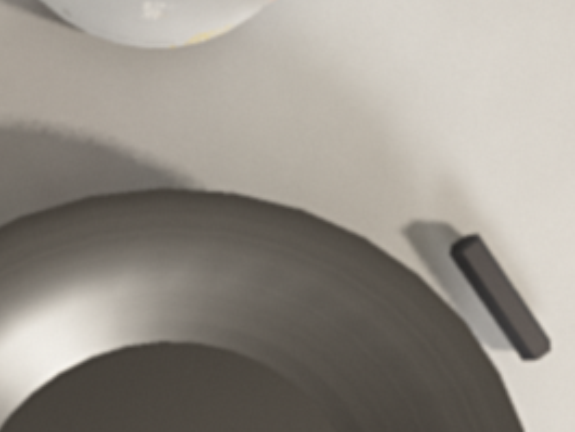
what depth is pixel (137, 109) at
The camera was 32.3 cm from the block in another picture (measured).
17.5 cm.

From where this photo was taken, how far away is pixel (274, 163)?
18.3 cm.

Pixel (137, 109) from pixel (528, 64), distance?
8.6 cm.

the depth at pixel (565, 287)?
20 cm.

